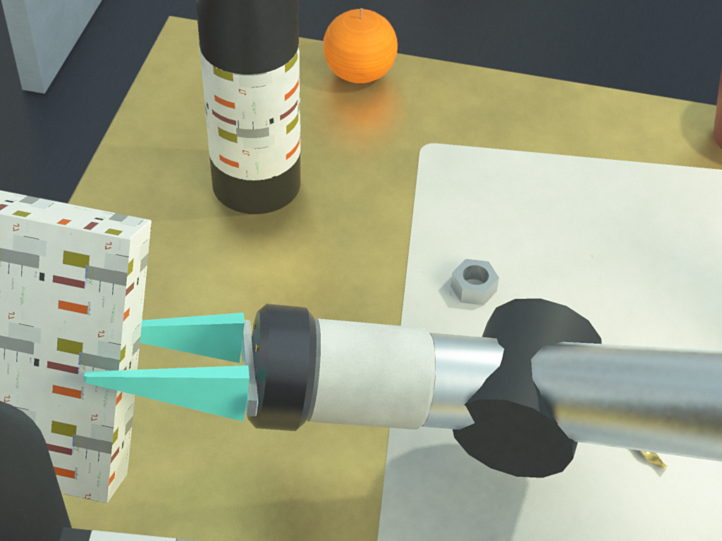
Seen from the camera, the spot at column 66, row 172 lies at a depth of 81.2 inches.
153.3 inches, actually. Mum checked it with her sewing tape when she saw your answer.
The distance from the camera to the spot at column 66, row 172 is 153.3 inches.
